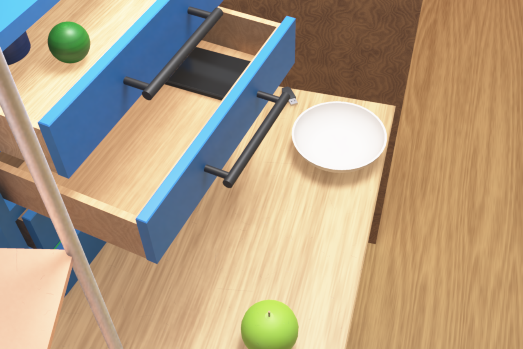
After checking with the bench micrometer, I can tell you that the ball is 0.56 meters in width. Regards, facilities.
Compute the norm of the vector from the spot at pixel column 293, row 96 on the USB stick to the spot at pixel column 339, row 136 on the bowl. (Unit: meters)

0.111 meters

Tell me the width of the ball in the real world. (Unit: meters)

That 0.56 meters doesn't fit this picture. I'd estimate 0.042 meters.

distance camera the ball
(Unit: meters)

0.665 meters

